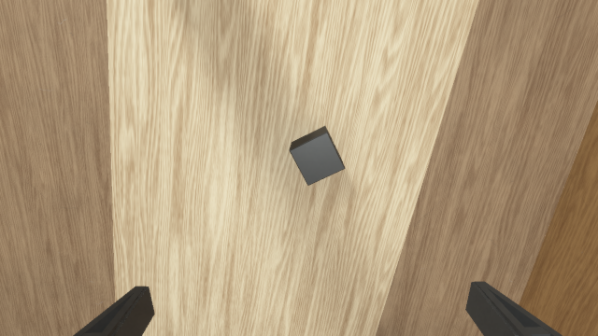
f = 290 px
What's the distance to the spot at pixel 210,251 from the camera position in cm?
37.6 centimetres

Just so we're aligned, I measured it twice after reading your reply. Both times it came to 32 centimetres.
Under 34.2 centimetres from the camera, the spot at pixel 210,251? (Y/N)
Y

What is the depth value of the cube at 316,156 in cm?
24.6 centimetres

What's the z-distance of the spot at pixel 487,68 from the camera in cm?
25.5 centimetres

